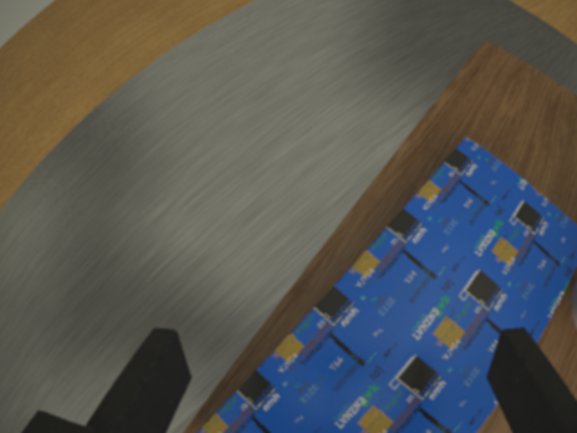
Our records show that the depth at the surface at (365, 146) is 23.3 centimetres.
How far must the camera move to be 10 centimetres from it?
13.3 centimetres.
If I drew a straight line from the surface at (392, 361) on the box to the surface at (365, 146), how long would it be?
14.9 centimetres.
